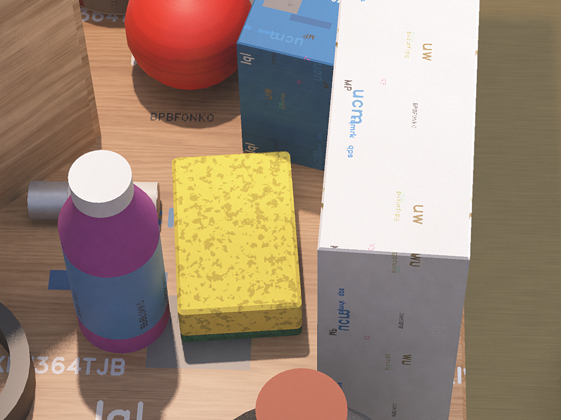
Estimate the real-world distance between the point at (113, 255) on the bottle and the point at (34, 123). Around 0.127 meters
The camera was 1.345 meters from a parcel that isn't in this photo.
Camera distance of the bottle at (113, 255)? Around 0.894 meters
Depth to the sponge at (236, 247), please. Around 0.969 meters
